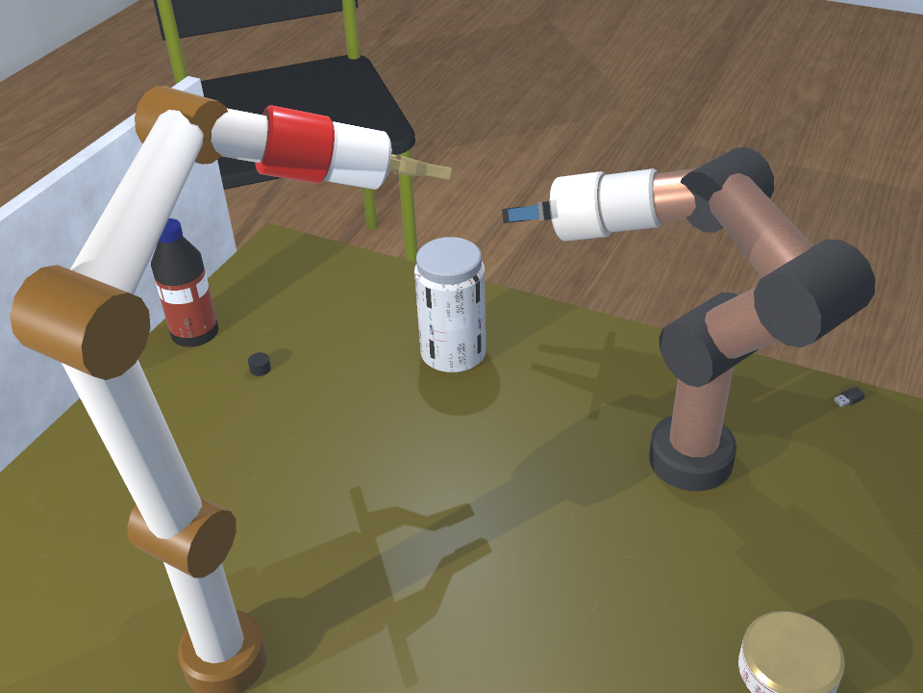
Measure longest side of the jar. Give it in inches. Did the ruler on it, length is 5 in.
5 in end to end.
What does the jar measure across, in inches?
2.4 in
